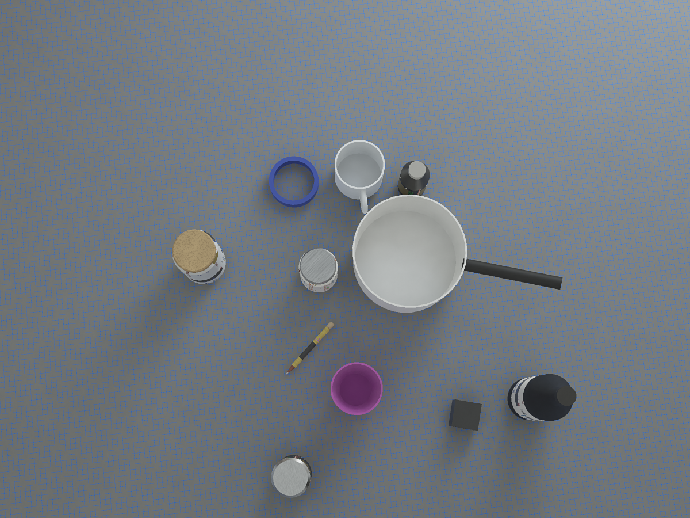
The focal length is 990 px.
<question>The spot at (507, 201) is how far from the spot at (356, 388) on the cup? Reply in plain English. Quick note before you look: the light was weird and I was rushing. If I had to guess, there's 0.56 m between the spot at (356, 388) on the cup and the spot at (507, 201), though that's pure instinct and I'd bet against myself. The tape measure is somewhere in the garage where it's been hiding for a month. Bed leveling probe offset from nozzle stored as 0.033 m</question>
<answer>They're about 0.45 m apart.</answer>
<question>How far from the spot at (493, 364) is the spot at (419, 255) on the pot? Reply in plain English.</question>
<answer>Around 0.24 m, point to point.</answer>
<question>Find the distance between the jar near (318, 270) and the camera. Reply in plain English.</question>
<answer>It's about 1.73 m away.</answer>
